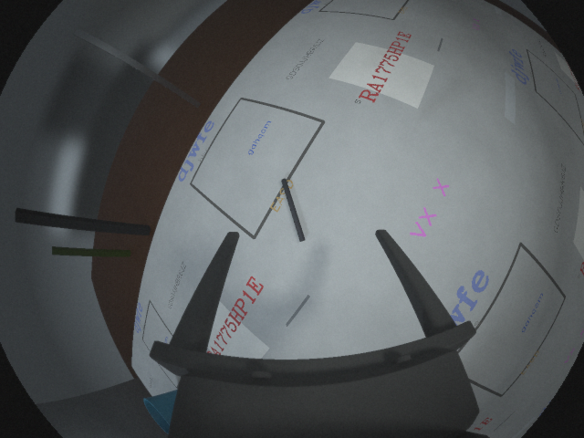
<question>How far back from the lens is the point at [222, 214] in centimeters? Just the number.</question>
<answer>22.1</answer>
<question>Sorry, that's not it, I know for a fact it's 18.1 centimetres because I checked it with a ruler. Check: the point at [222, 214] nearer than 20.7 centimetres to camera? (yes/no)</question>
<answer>Yes.</answer>
